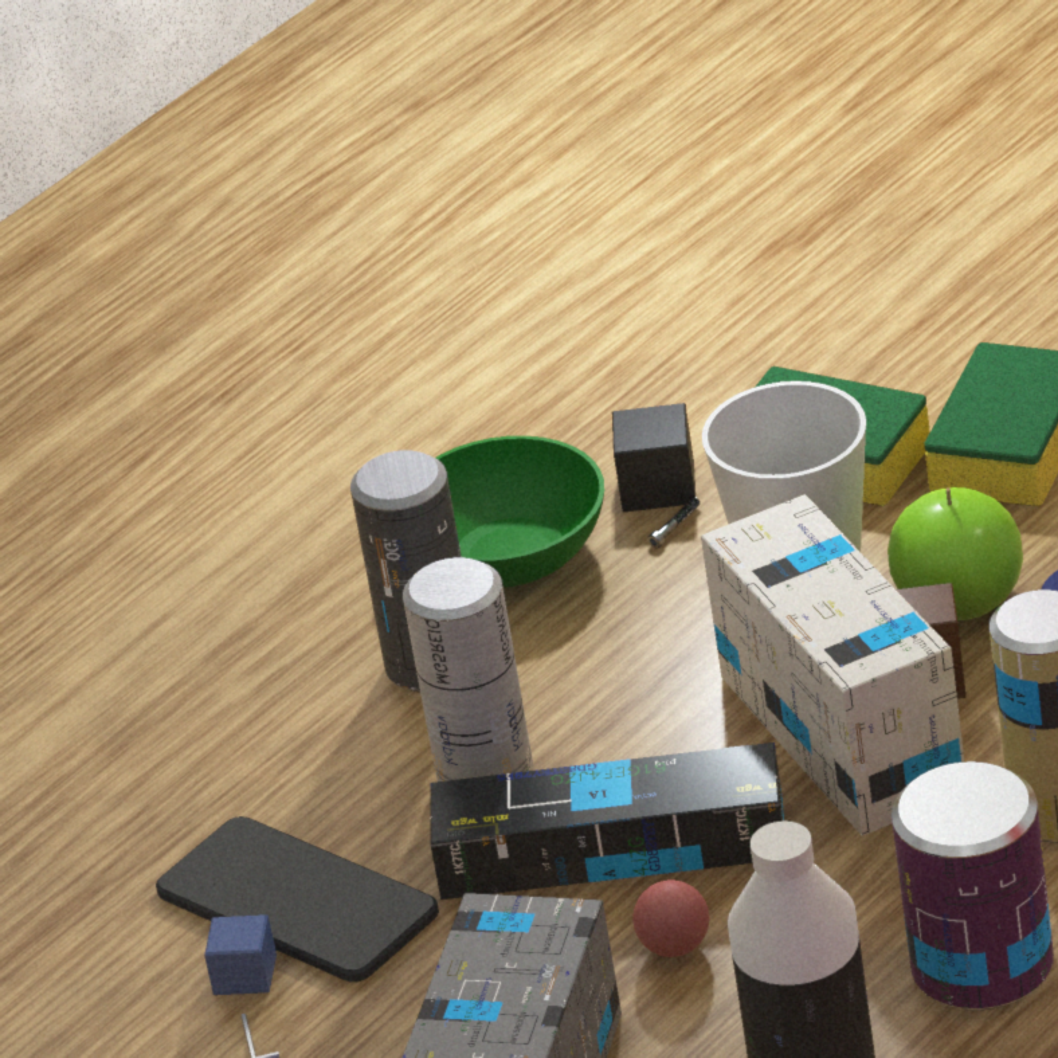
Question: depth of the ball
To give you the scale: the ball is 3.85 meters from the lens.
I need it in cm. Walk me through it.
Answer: Distance from the camera = 385.0 cm (your figure)
No estimate is needed, so the answer is 385.0 cm.
